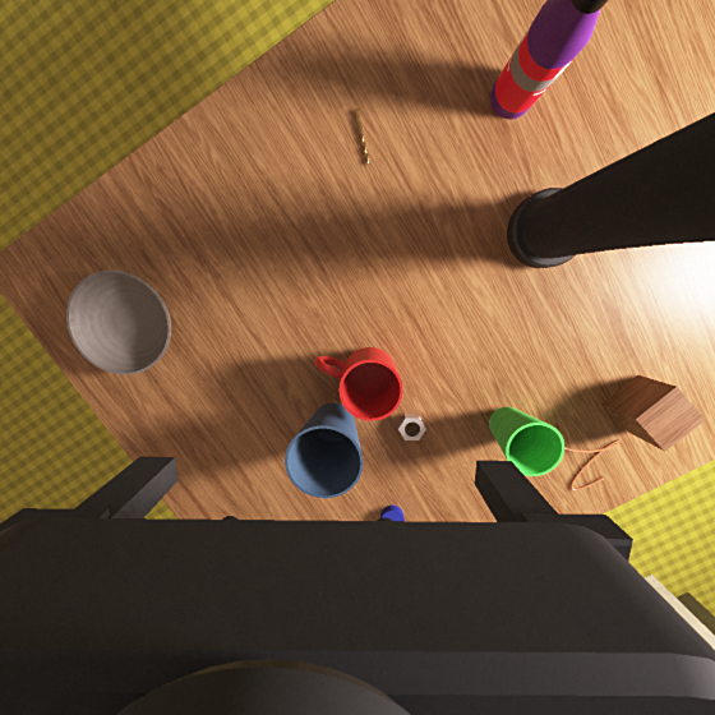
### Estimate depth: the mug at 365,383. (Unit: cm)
45.4cm

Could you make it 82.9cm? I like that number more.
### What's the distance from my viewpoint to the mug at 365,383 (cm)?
45.4cm

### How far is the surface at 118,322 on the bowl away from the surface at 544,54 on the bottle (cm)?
54.6cm

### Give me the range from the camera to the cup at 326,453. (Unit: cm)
44.2cm

